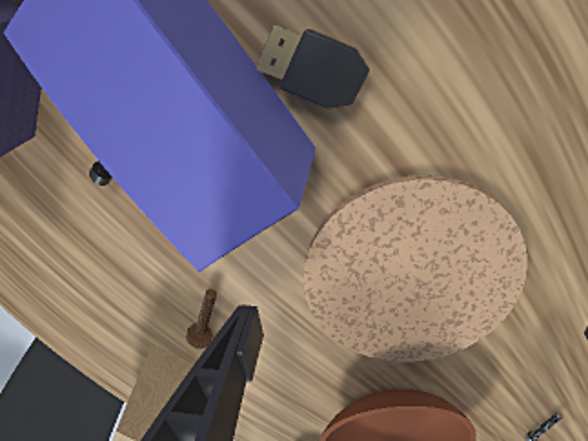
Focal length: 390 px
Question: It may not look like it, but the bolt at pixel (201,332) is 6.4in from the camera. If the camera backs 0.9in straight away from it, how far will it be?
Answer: 7.3in

